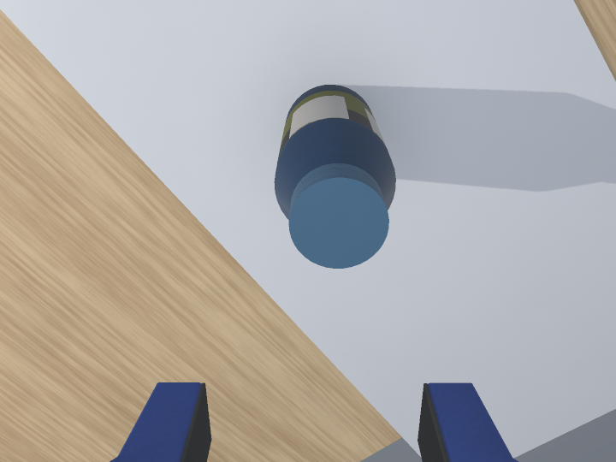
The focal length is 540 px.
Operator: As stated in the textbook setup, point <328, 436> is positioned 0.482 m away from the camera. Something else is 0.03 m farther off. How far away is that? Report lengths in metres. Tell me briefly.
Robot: That comes to 0.512 m.
